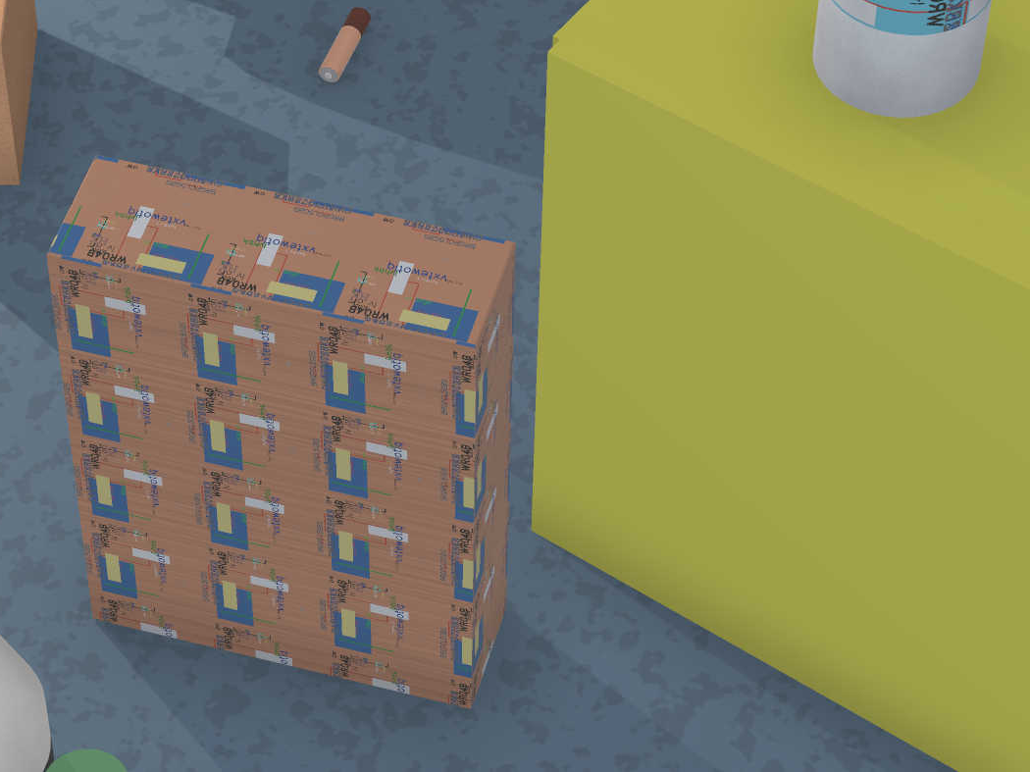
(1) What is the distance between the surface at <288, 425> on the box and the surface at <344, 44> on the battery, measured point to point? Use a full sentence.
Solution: The direct distance between the surface at <288, 425> on the box and the surface at <344, 44> on the battery works out to 0.39 m.
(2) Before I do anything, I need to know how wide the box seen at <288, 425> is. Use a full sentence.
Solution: The span of the box seen at <288, 425> from edge to edge is 0.18 m.
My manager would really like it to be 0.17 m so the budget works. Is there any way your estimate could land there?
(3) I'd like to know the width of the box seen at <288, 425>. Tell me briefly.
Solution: The width of the box seen at <288, 425> is 0.18 m.
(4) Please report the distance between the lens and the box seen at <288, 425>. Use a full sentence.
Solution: Along the camera's viewing axis, the box seen at <288, 425> is 1.27 m out.
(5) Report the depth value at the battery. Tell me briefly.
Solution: Measured from the camera, the battery is 1.62 m away.
